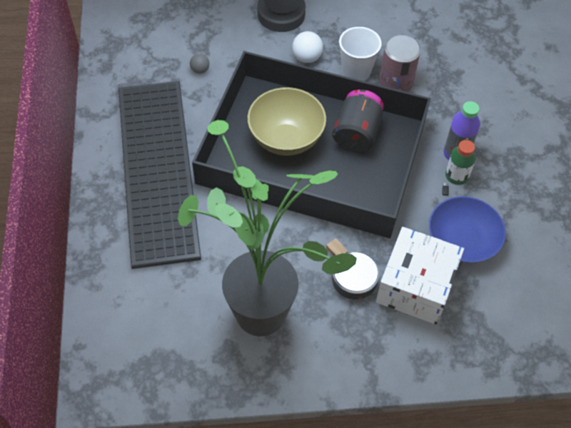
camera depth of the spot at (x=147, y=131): 5.6 feet.
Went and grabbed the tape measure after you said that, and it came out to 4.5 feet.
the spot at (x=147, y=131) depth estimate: 4.5 feet.
